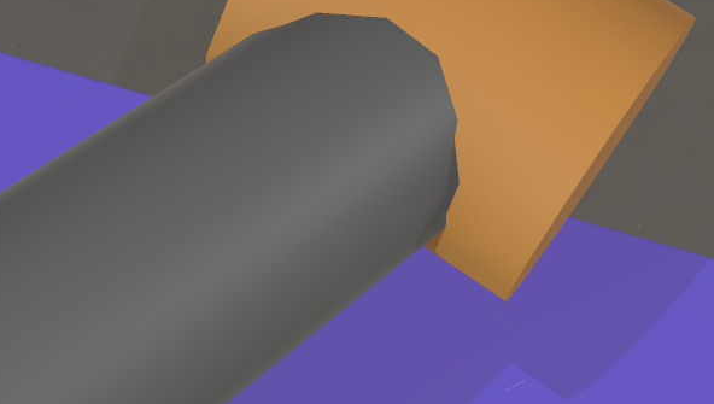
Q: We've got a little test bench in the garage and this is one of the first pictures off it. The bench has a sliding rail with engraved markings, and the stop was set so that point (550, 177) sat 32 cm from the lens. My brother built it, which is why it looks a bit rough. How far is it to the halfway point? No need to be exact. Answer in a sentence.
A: That would be 16 cm.
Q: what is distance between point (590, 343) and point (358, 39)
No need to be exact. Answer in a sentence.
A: It comes to 45 cm.
